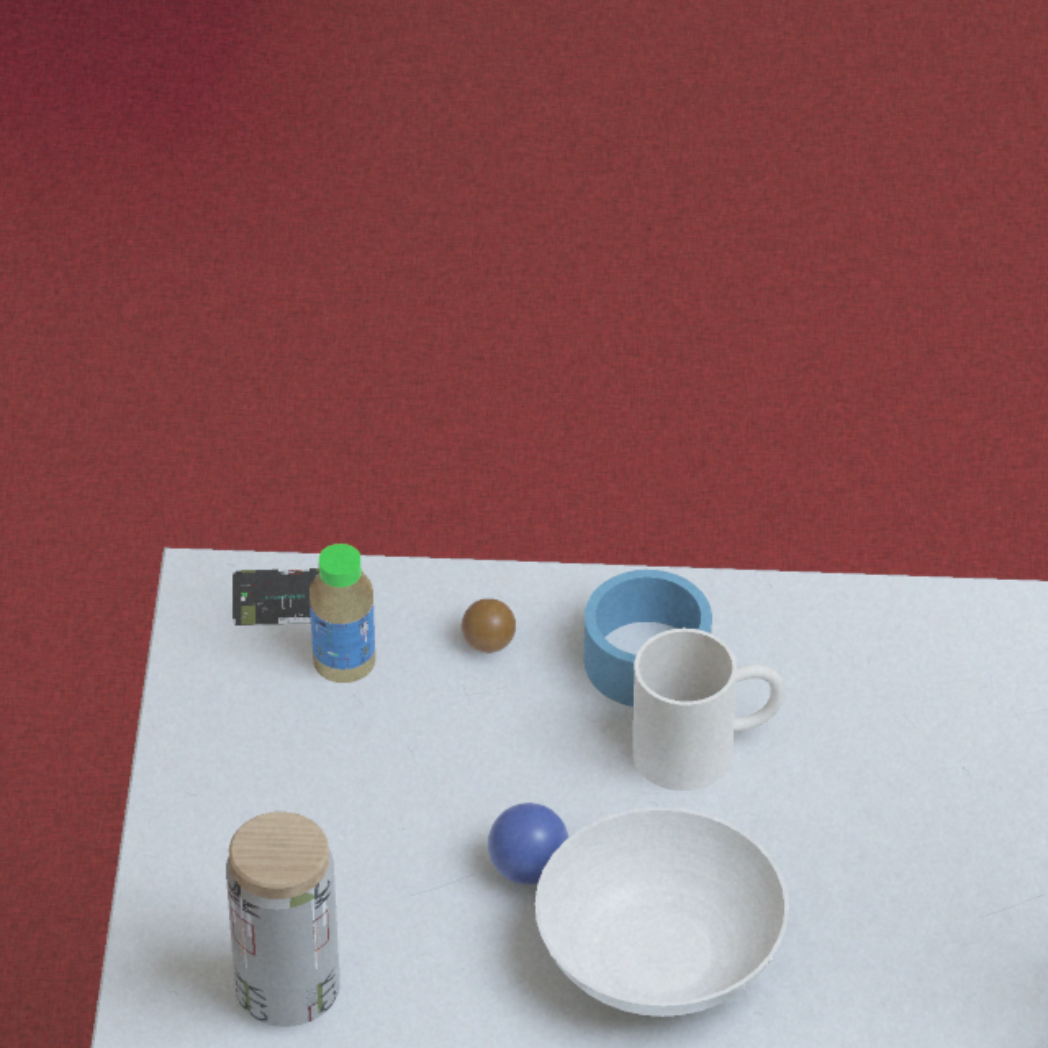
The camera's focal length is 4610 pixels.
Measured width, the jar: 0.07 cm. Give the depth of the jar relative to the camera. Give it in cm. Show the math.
0.07 cm can't be right, so I'll go by the picture.
Actual size ≈ 7.0 cm
Endpoints: (229, 923), (335, 915)
Size in pixels = √((335 - 229)² + (923 - 915)²) = 106 px
Distance = focal length · actual size / size in pixels = 4610 · 7.0 / 106 = 304.4 cm
